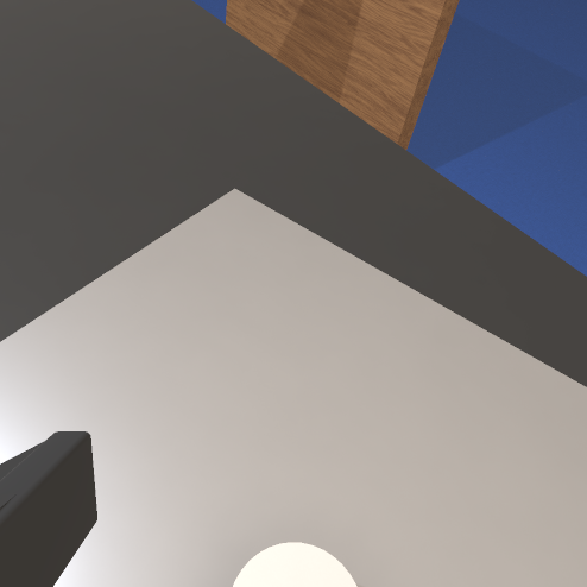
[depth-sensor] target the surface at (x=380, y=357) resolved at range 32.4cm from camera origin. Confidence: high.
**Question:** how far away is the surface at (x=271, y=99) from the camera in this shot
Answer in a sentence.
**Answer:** Relative to the camera, the surface at (x=271, y=99) sits at a depth of 52.9cm.

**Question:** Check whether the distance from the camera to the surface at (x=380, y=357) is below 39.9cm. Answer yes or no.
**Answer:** Yes.

